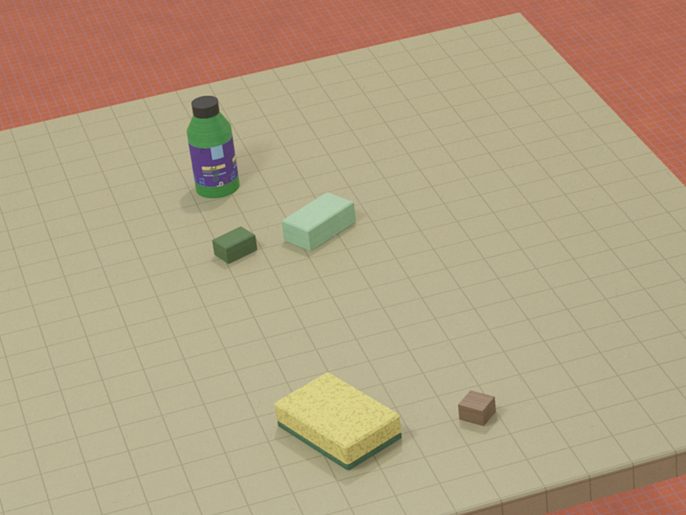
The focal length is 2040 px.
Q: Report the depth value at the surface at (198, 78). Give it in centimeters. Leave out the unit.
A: 404
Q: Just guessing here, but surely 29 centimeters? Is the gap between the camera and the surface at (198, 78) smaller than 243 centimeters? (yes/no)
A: No.
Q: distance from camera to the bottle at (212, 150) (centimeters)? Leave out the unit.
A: 224
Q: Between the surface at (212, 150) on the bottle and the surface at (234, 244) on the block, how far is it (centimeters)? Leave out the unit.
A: 14
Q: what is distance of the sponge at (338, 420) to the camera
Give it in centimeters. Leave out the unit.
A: 185
